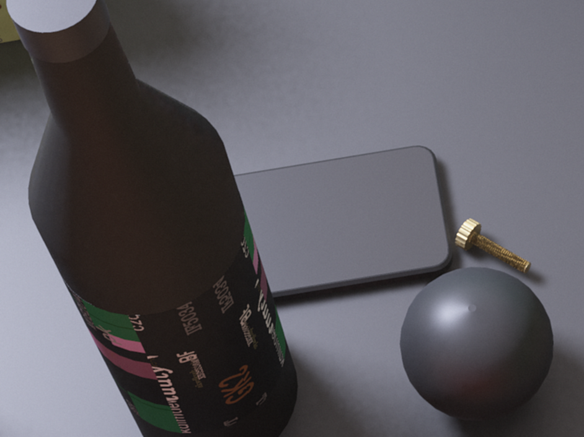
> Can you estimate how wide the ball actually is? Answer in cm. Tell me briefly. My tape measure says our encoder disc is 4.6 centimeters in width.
The physical width of the ball comes out to 6.5 centimeters.
